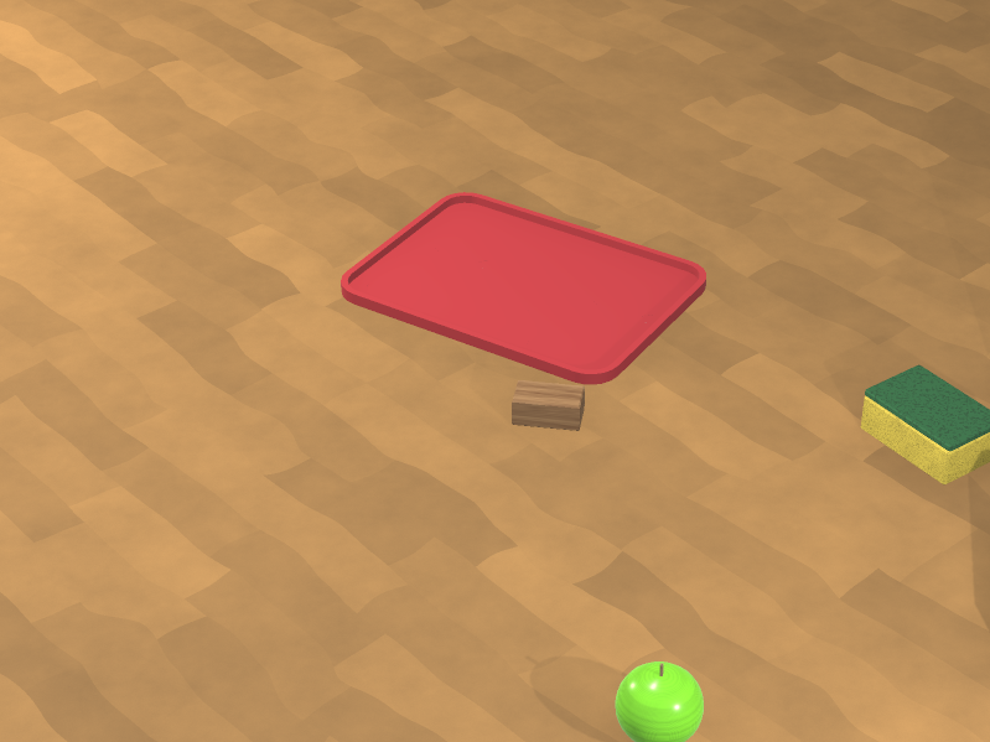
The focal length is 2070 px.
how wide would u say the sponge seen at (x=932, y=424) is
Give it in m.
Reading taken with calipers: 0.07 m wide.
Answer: 0.07 m.
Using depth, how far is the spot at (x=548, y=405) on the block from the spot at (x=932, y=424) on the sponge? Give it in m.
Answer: 0.3 m.
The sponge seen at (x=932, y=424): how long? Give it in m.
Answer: 0.1 m.
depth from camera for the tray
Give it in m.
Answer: 1.8 m.
